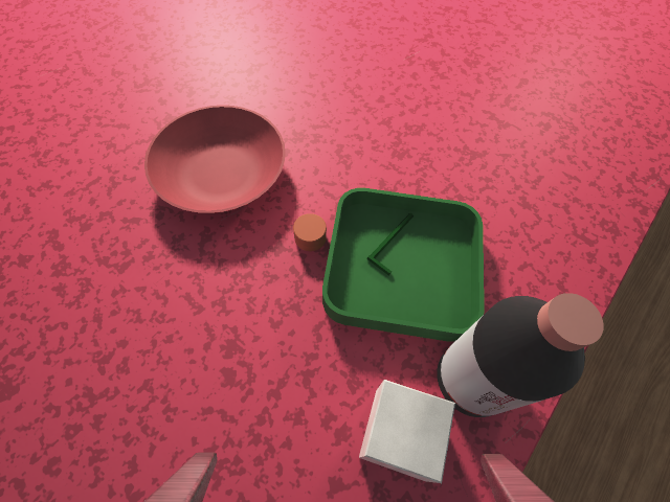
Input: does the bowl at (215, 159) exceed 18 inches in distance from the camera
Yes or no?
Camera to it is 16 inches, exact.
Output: no
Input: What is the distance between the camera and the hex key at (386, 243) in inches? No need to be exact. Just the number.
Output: 14
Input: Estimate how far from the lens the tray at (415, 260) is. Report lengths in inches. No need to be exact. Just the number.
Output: 14
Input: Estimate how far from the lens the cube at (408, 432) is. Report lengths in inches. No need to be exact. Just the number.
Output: 10
